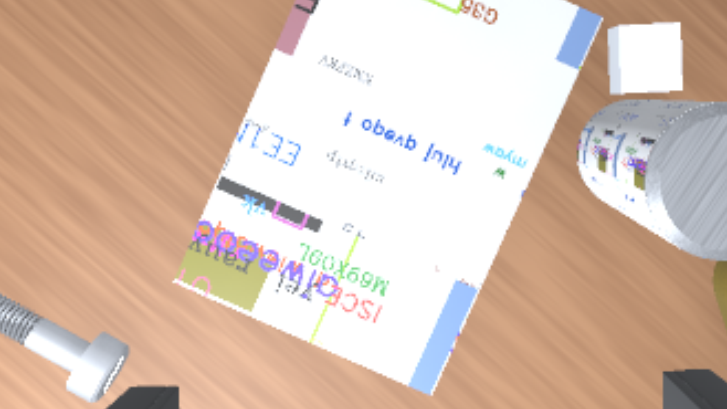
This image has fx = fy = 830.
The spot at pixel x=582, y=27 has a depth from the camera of 38.2 cm.
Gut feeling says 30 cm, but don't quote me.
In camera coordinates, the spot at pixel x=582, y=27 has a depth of 38.2 cm.
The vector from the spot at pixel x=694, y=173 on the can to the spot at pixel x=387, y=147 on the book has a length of 16.2 cm.
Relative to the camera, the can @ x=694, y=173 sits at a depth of 26.8 cm.
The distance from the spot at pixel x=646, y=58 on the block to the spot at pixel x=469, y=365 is 17.2 cm.
